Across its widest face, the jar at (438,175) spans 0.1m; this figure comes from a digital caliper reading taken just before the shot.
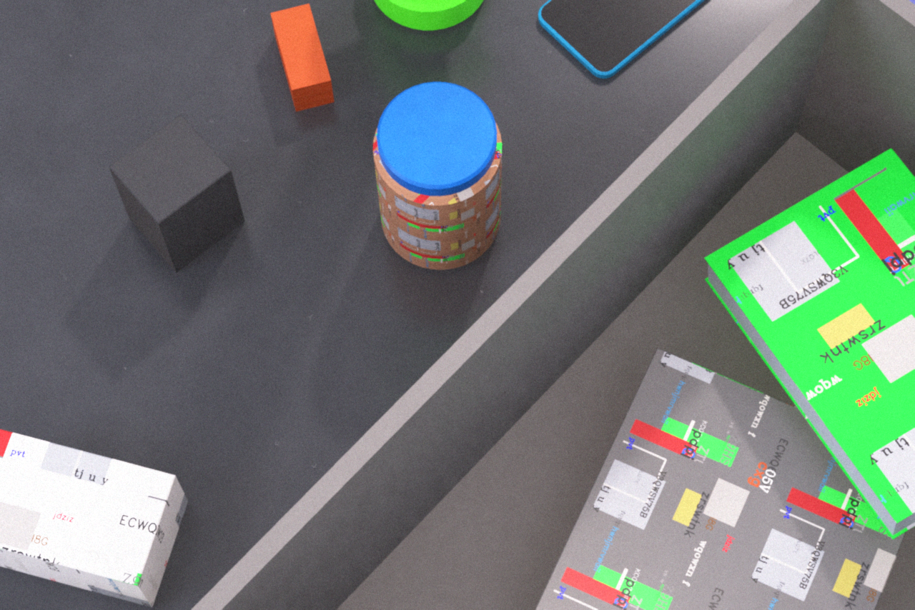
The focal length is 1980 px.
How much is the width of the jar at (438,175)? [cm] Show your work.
Physical size ≈ 10.0 cm (as stated)
So the width is 10.0 cm.
